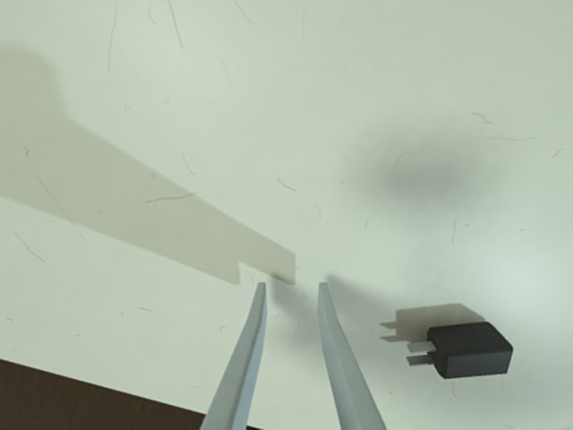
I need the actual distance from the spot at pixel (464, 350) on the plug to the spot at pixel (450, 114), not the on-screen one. 13.7 cm.
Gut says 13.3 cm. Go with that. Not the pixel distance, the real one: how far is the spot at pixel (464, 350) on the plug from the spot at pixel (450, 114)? 13.7 cm.
